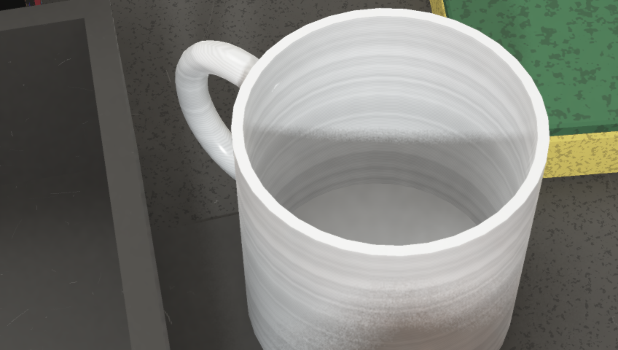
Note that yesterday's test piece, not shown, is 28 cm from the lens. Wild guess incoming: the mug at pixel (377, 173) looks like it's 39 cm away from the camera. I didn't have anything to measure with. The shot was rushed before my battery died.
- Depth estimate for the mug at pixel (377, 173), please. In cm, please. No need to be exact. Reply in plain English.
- The range from the camera to the mug at pixel (377, 173) is 43 cm.
